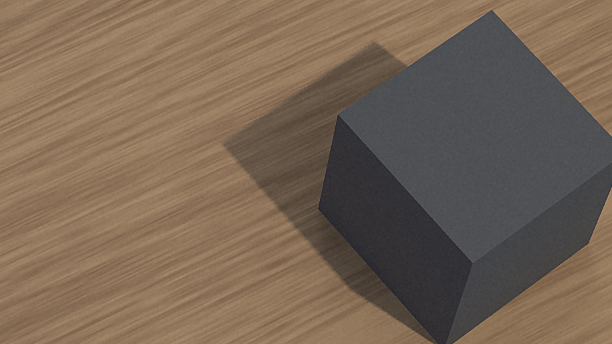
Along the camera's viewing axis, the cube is 23 inches out.
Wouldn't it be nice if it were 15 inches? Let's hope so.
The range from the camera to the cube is 23 inches.
